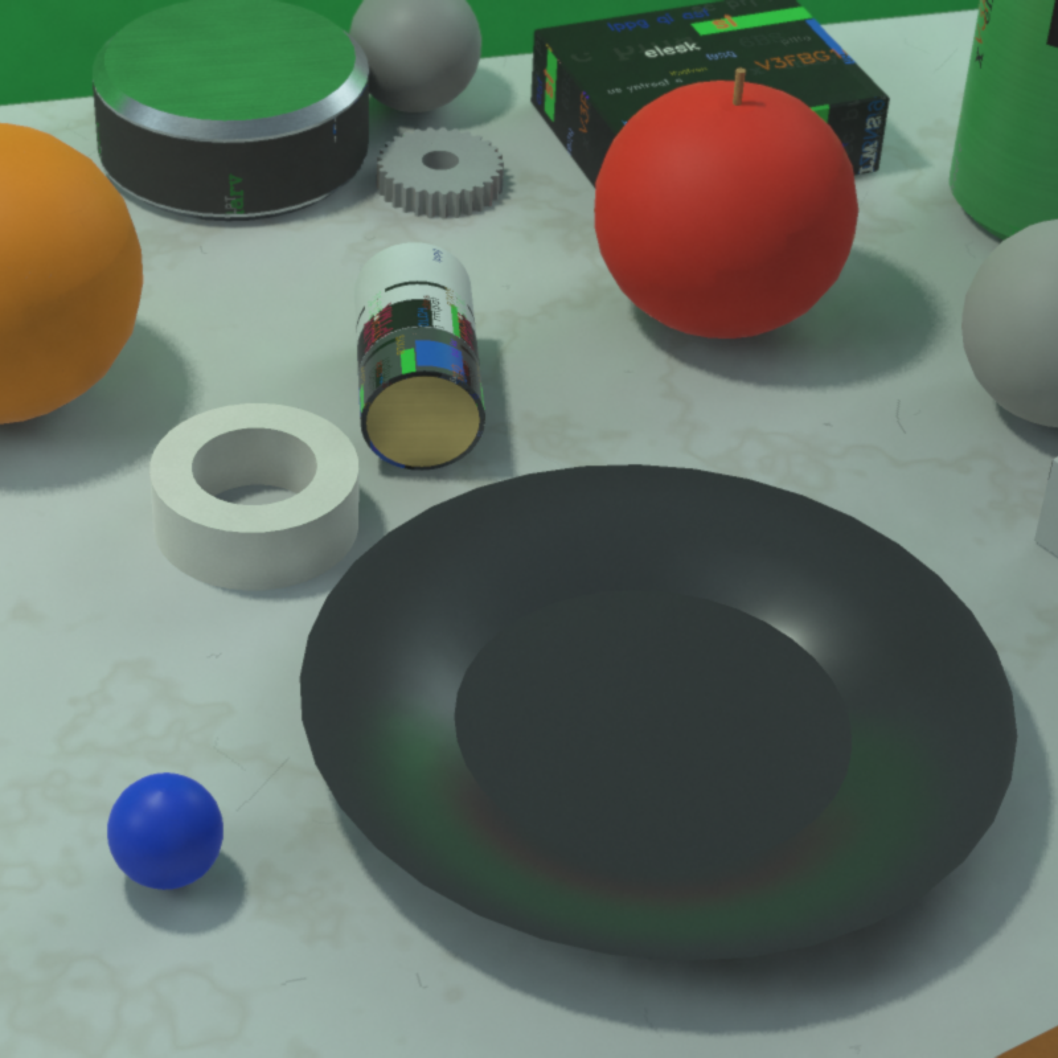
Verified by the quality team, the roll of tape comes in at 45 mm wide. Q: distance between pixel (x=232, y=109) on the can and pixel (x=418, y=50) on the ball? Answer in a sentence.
A straight line from pixel (x=232, y=109) on the can to pixel (x=418, y=50) on the ball would be 63 mm long.
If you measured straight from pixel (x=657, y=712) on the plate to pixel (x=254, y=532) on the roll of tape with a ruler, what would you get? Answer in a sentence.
A string stretched from pixel (x=657, y=712) on the plate to pixel (x=254, y=532) on the roll of tape would measure 95 mm.
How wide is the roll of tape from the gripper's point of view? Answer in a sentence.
The width of the roll of tape is 45 mm.
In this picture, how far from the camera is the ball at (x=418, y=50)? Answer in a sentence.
The ball at (x=418, y=50) sits 676 mm from the camera.
